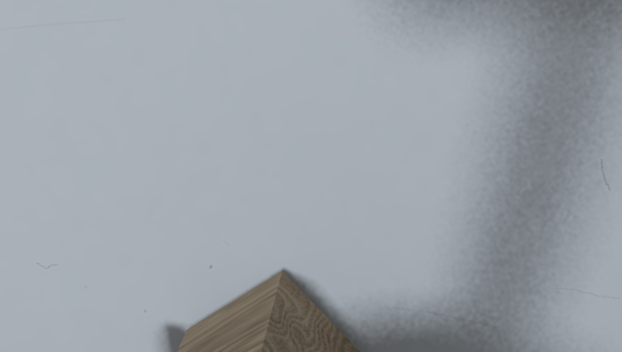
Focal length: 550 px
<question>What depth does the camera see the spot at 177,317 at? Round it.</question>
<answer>17 centimeters</answer>
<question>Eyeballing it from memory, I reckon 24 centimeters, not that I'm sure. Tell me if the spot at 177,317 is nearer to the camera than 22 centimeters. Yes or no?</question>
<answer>yes</answer>
